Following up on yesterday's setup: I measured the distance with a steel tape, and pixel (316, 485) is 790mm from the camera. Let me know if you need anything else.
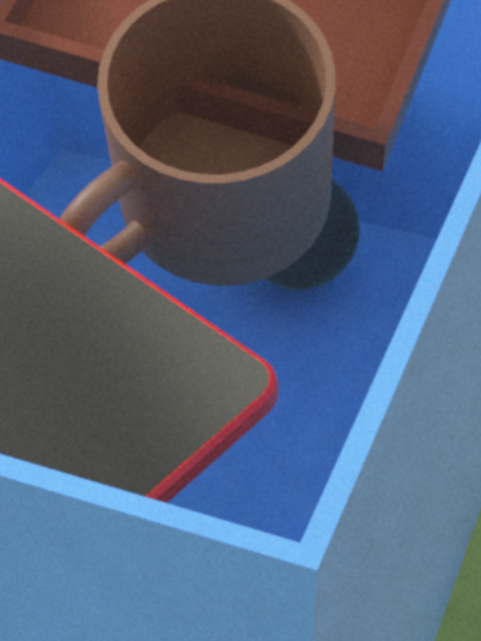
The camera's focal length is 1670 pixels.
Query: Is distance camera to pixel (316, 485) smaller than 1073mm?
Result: Yep.
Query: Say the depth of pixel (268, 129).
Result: 715mm.
